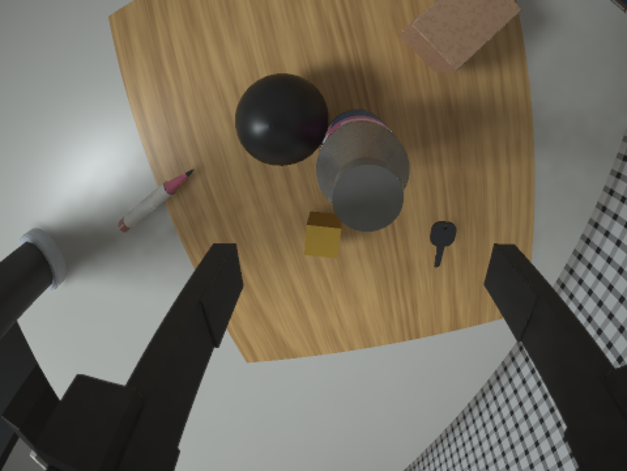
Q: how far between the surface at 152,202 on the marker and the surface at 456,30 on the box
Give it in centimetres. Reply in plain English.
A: As the crow flies, the surface at 152,202 on the marker to the surface at 456,30 on the box is 29 cm.
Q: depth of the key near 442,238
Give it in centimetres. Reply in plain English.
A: The distance between the lens and the key near 442,238 is 28.7 cm.
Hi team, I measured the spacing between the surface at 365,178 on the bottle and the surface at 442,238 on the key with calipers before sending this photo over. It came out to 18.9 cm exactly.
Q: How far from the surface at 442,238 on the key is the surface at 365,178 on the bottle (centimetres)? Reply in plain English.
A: From the surface at 365,178 on the bottle to the surface at 442,238 on the key it is 18.9 cm.
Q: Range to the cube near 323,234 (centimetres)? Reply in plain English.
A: The cube near 323,234 sits 26.8 cm from the camera.
